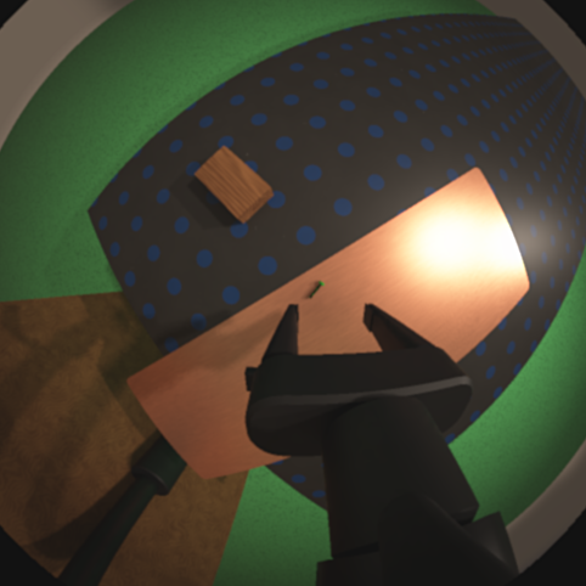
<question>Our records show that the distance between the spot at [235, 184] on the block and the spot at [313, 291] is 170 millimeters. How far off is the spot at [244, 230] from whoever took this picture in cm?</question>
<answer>It's 30.2 cm away.</answer>
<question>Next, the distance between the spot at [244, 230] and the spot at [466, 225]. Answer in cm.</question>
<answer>33.5 cm</answer>
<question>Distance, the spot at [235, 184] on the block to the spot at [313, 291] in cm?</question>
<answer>17 cm</answer>
